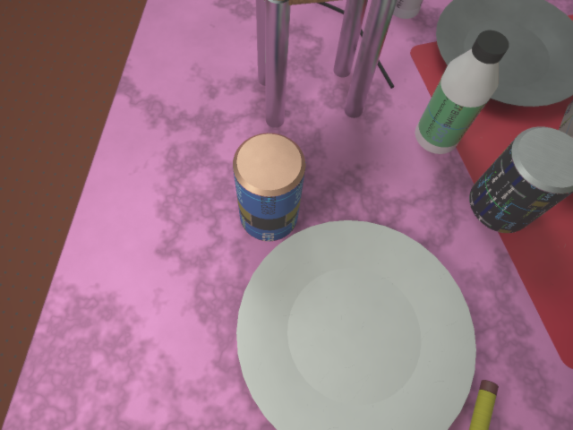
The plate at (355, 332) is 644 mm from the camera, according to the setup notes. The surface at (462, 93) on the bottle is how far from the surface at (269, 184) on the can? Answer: 311 mm
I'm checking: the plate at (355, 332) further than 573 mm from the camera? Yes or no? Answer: yes
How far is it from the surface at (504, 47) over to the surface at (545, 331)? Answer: 403 mm
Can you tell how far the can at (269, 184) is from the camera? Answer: 550 mm
